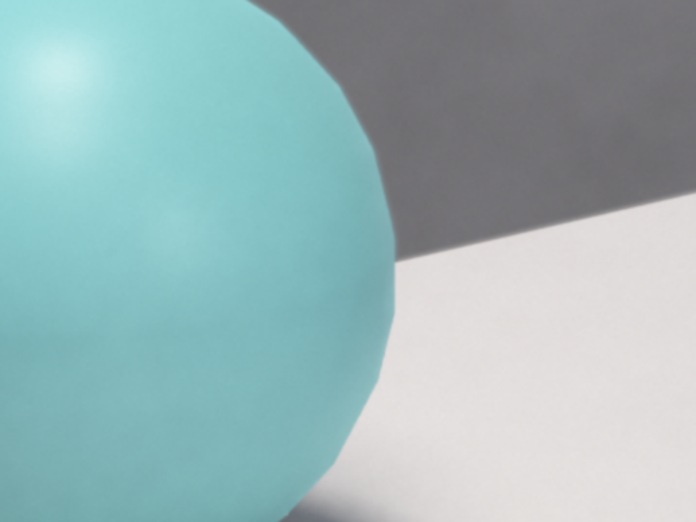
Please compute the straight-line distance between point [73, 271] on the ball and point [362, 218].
3.7 cm
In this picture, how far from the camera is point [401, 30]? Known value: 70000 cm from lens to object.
About 325.7 cm, going by the photo. Is 70000 cm a typo?
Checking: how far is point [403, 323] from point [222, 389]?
12.6 cm
